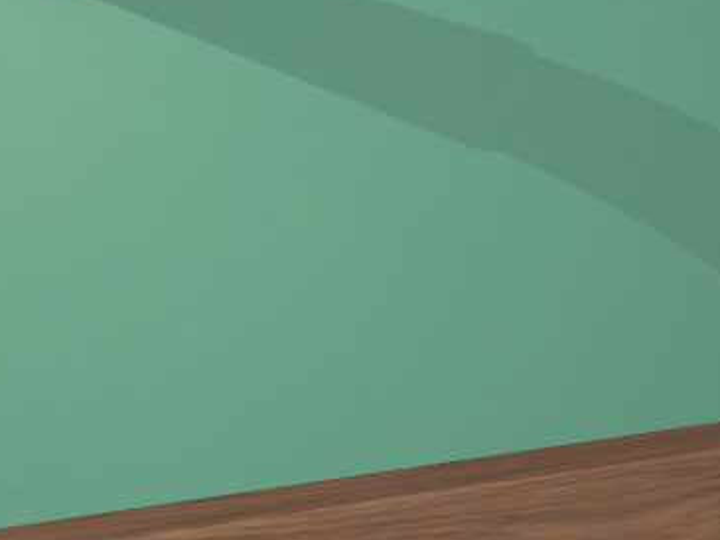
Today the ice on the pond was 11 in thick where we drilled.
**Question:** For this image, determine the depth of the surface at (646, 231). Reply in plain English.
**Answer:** Seen from the camera, the surface at (646, 231) lies at a depth of 50 in.

